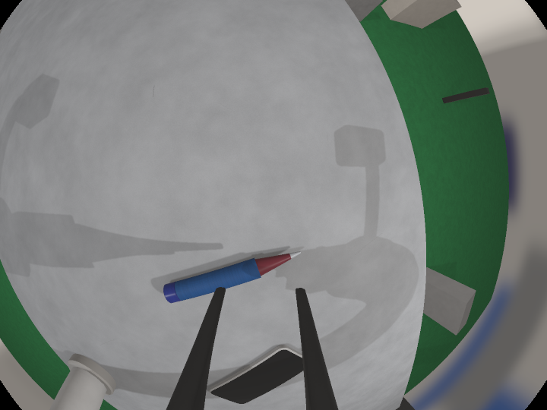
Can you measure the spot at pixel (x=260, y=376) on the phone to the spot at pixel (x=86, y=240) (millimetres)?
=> Roughly 260 mm.
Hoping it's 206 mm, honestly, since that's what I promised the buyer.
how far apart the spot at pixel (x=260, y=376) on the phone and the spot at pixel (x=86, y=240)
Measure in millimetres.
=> Roughly 260 mm.
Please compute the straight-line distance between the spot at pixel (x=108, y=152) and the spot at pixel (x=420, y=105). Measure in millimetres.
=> Roughly 1718 mm.
